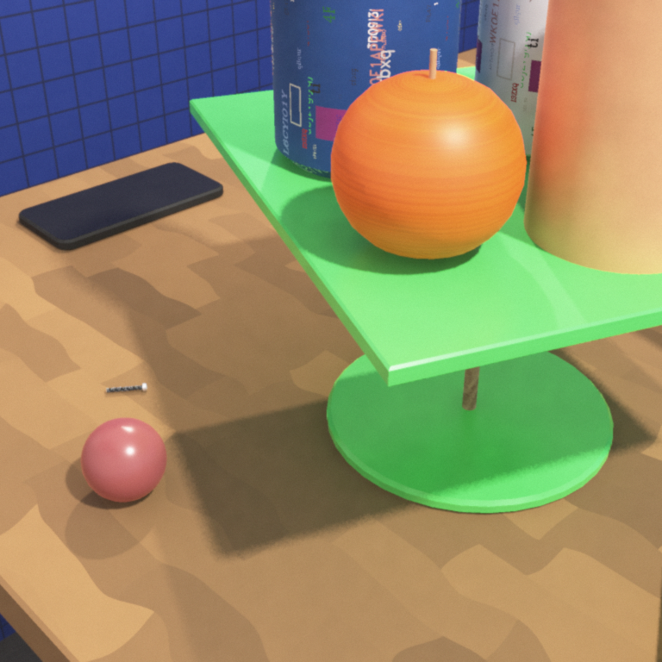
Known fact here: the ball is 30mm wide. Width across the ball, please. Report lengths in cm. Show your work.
True span = 3.0 cm (given)
No estimate is needed, so the answer is 3.0 cm.
